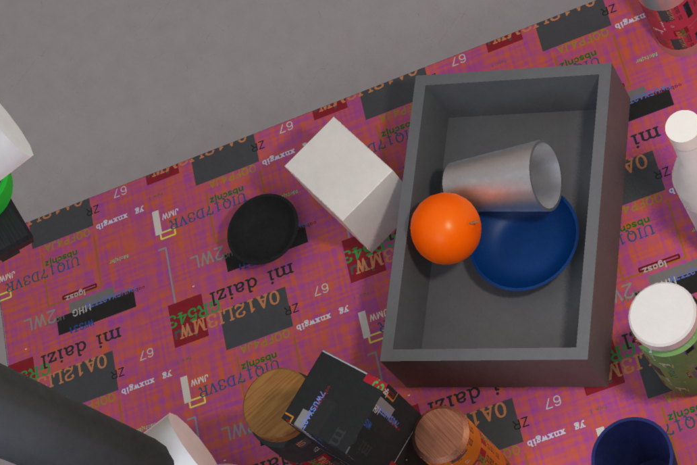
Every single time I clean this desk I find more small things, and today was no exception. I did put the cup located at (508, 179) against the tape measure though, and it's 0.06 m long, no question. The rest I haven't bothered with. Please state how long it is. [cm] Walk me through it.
Actual size = 6.0 cm (from the question)
No estimate is needed, so the answer is 6.0 cm.
